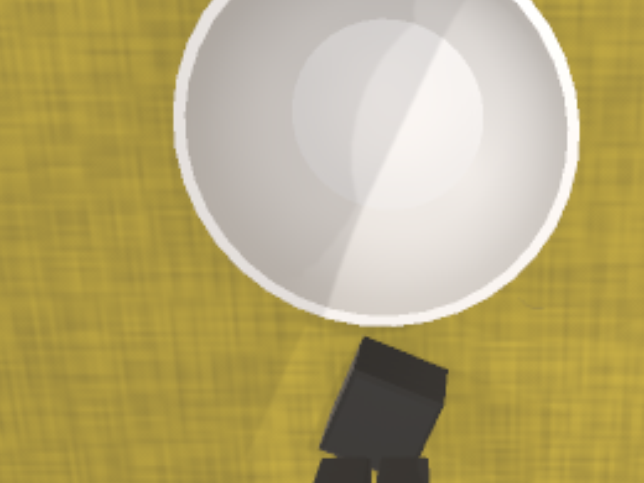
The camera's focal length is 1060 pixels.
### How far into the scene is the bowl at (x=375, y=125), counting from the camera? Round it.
Approx. 30 cm.

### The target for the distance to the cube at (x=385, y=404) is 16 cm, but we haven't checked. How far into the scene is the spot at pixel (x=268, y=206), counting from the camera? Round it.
Approx. 30 cm.

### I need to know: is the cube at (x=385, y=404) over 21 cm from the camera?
Yes.

